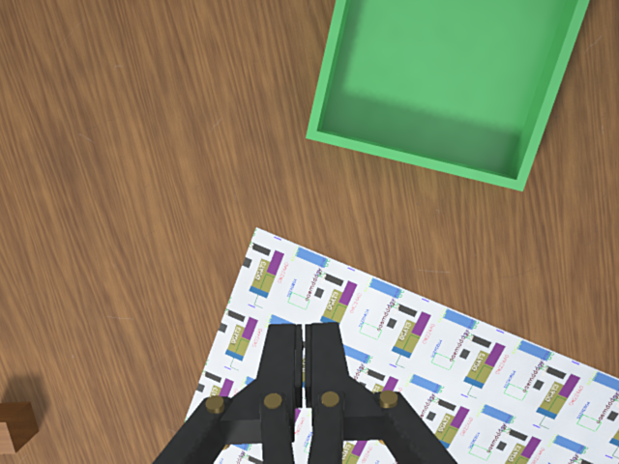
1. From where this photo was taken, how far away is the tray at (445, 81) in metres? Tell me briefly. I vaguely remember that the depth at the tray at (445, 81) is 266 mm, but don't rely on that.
The range from the camera to the tray at (445, 81) is 0.3 m.
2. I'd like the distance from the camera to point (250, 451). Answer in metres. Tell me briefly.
The distance between the lens and point (250, 451) is 0.389 m.
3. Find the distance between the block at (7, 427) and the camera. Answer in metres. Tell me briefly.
The camera is separated from the block at (7, 427) by 0.382 m.
